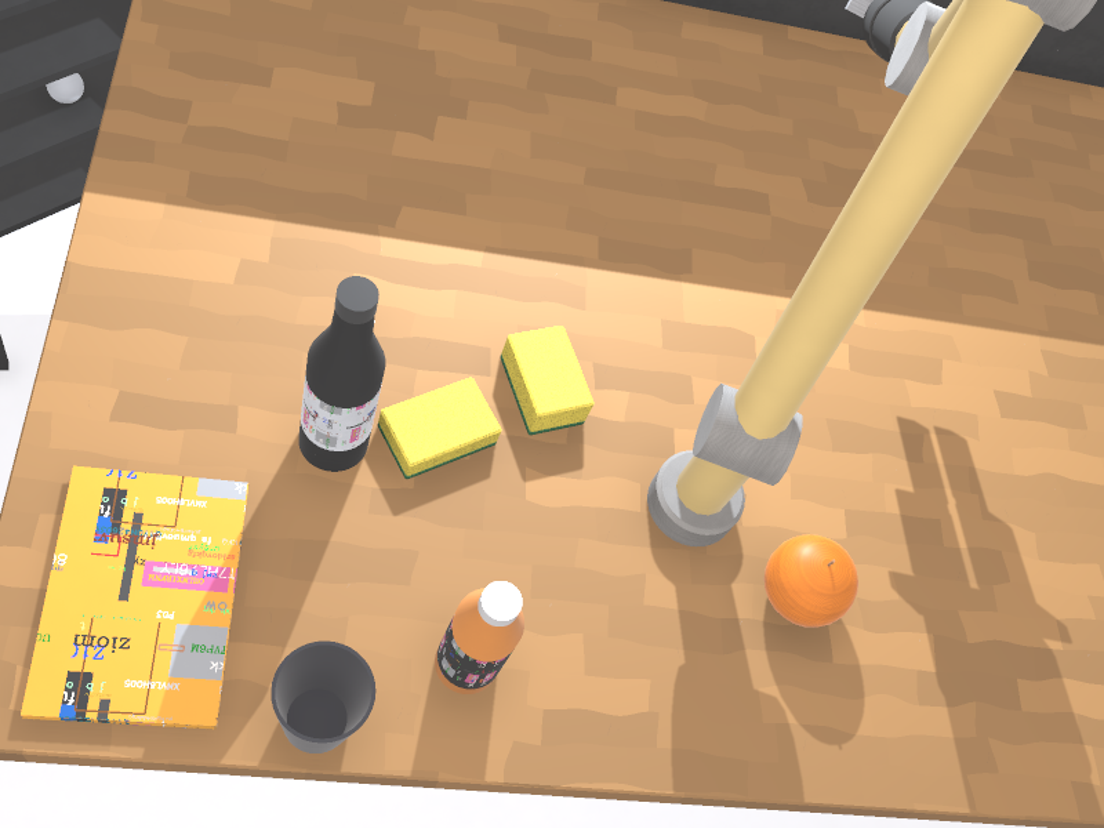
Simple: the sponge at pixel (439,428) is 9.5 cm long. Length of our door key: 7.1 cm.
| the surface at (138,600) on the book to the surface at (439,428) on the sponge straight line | 28.1 cm |
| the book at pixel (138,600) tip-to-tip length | 20.2 cm |
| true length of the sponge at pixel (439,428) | 9.5 cm |
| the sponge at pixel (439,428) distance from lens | 104.8 cm |
